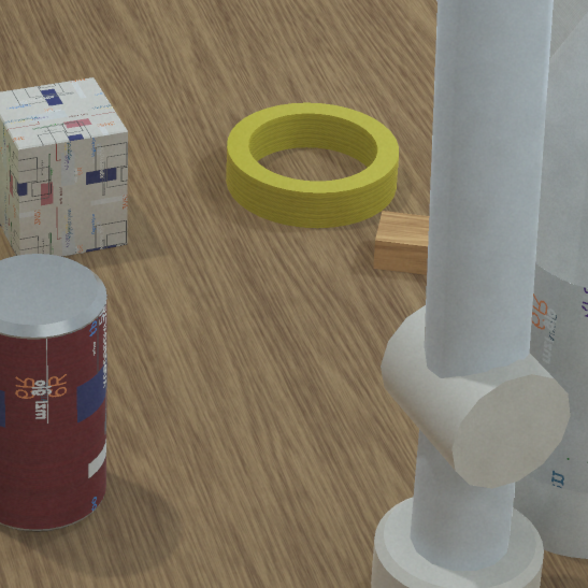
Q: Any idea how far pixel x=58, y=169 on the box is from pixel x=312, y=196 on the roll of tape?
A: 0.15 m
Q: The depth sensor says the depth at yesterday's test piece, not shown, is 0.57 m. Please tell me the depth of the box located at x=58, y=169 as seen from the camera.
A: 1.37 m
